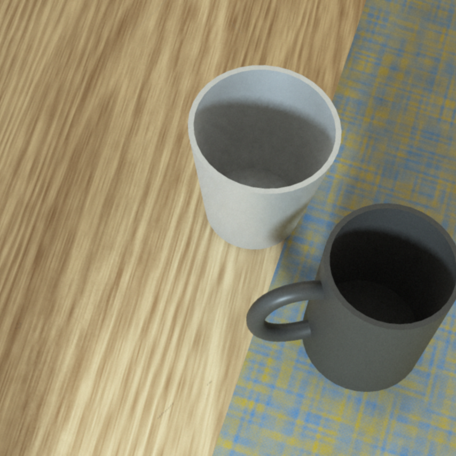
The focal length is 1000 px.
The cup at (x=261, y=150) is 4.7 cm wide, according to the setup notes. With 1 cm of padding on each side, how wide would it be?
6.7 cm
